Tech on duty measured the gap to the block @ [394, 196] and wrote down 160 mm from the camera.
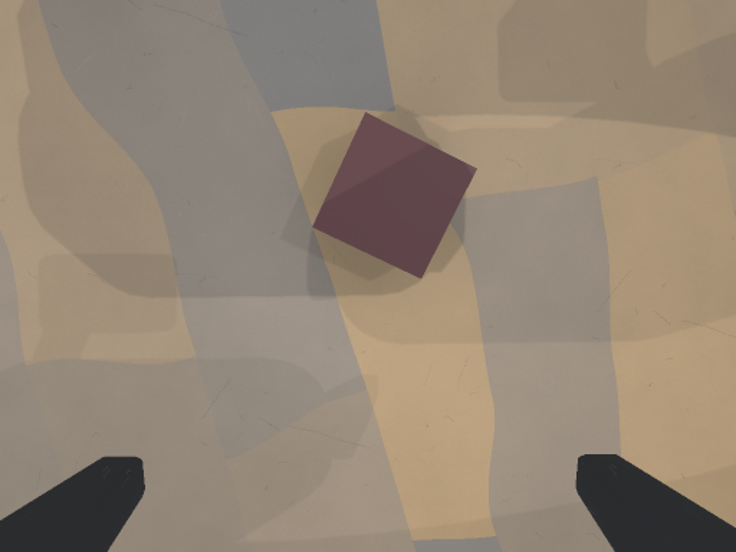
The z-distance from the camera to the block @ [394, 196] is 160 mm.
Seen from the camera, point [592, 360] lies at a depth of 214 mm.
